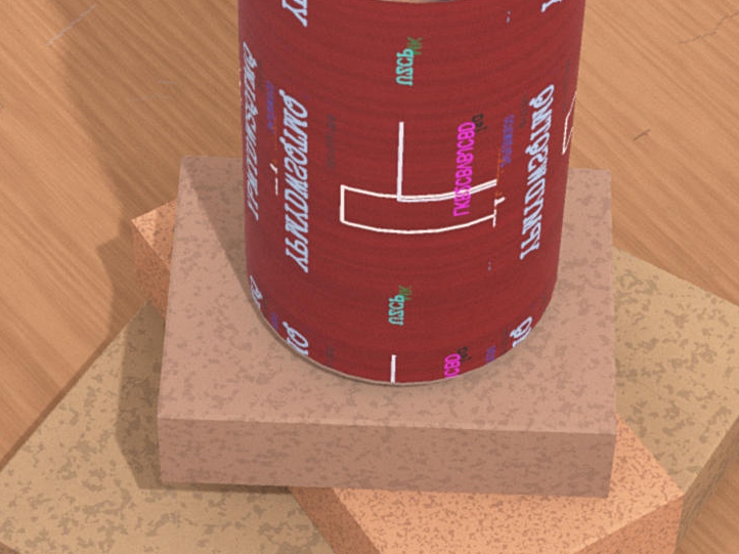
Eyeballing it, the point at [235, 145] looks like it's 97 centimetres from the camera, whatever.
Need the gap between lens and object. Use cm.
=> 74.4
